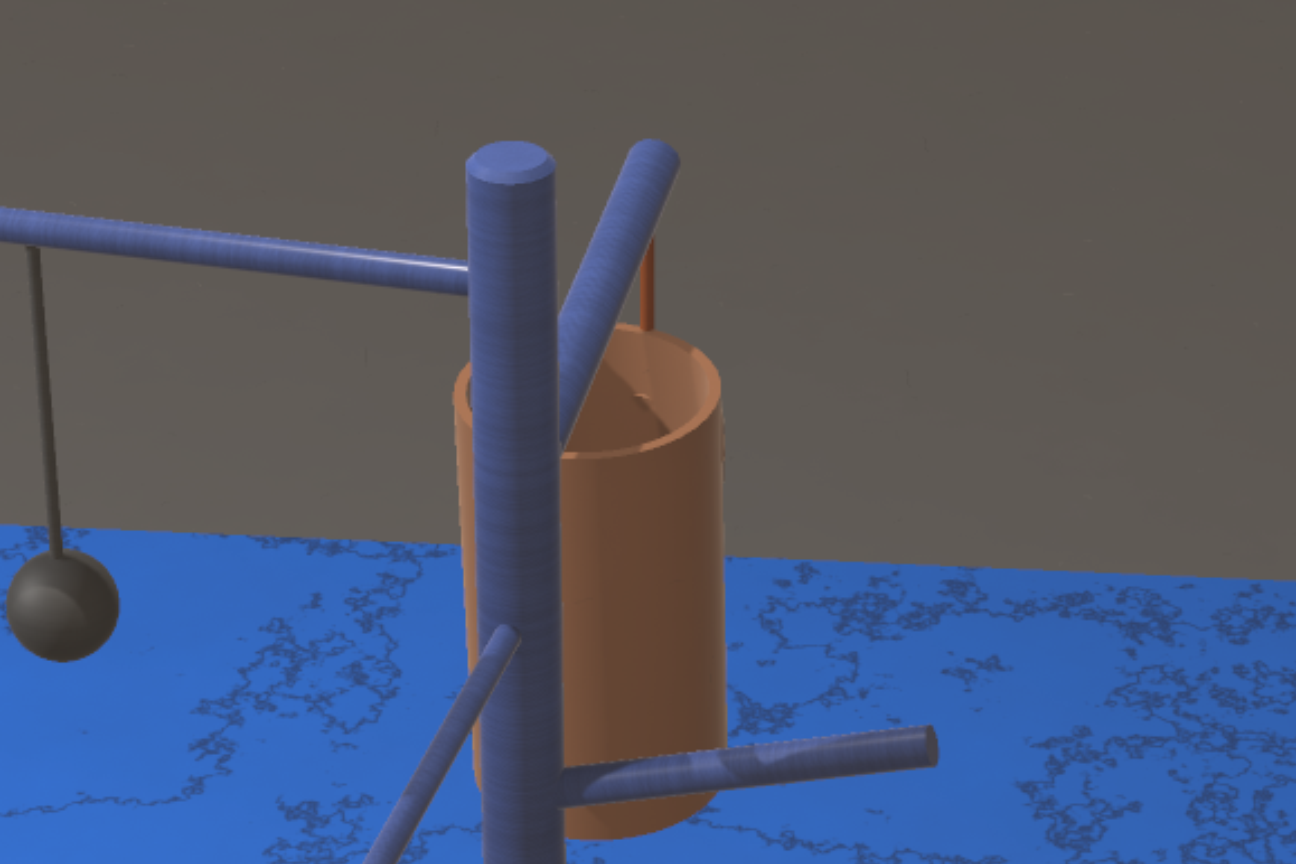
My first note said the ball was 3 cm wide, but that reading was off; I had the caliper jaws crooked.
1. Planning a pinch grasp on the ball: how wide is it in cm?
2.6
